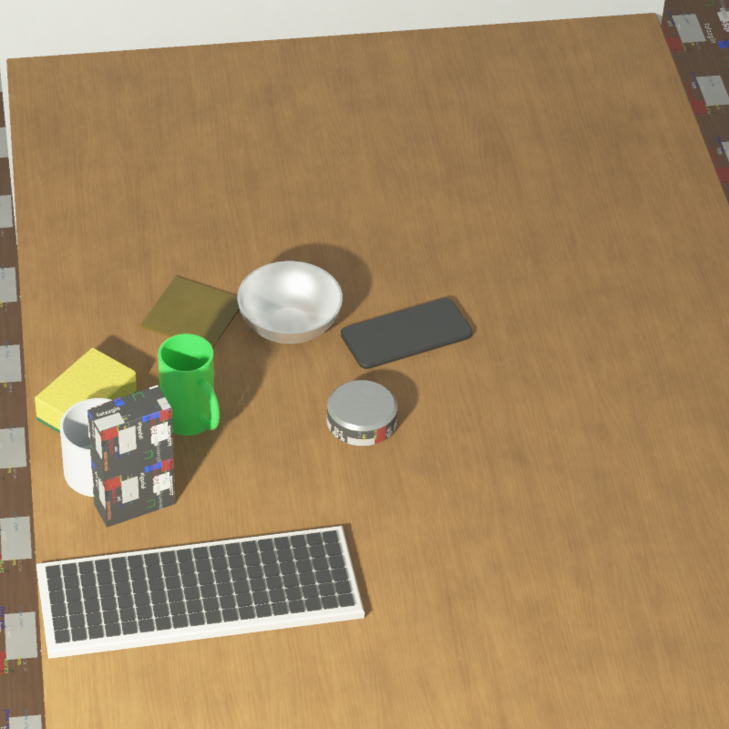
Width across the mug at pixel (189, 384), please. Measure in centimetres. 7 cm.
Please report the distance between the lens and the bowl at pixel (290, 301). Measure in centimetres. 301 cm.
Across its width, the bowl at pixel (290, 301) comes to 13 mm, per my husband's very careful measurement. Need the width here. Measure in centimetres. Roughly 13 cm. The 13 mm figure must have the wrong number or unit.
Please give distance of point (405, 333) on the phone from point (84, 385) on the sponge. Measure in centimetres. 42 cm.
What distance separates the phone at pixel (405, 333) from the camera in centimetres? 296 cm.
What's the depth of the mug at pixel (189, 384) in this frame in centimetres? 279 cm.
